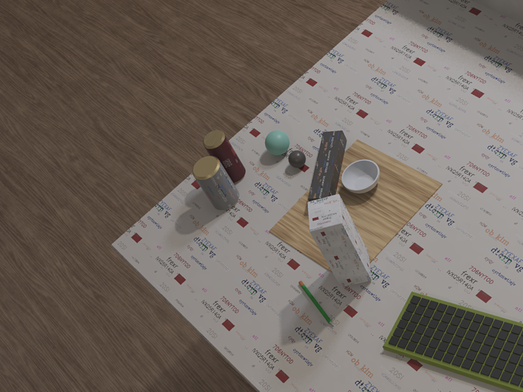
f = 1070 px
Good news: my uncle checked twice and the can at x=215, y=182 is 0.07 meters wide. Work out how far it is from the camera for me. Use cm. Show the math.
Actual span ~ 7.0 cm (your figure)
Edge pixels: (203, 191), (228, 174)
Span in the image = sqrt((228 - 203)**2 + (191 - 174)**2) = 30 px
Distance = focal length * actual span / span in the image = 1070 * 7.0 / 30 = 249.7 cm
